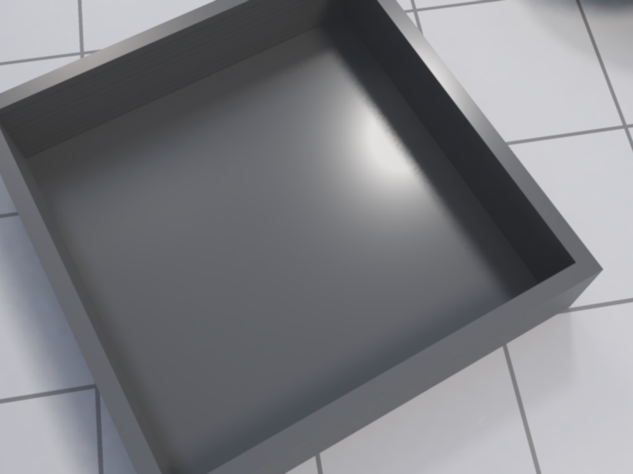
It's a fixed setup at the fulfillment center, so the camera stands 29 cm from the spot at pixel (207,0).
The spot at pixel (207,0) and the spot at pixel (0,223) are 11.1 cm apart.
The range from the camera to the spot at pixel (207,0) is 29 cm.
